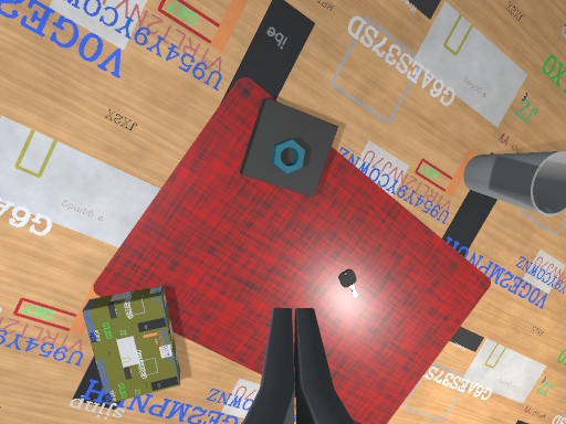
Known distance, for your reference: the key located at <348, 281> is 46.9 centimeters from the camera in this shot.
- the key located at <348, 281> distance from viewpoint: 46.9 centimeters
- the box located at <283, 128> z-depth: 38.1 centimeters
